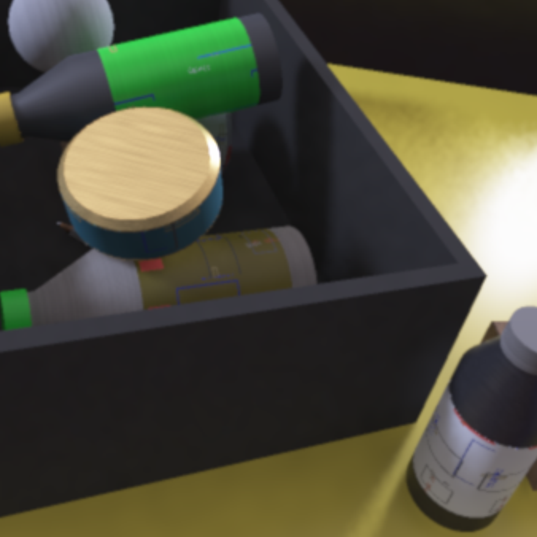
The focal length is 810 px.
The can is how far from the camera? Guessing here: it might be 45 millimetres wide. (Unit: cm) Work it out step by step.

Real size ≈ 8.1 cm
Edge pixels: (68, 208), (218, 158)
Size in the image = √((218 − 68)² + (208 − 158)²) = 158 px
Depth = focal length × real size / size in the image = 810 × 8.1 / 158 = 41.5 cm
